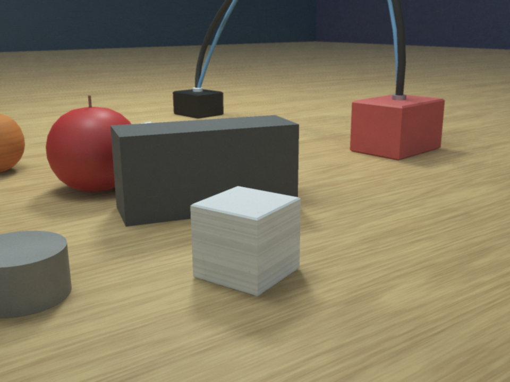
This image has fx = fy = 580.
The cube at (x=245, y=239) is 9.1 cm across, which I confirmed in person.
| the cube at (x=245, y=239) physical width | 9.1 cm |
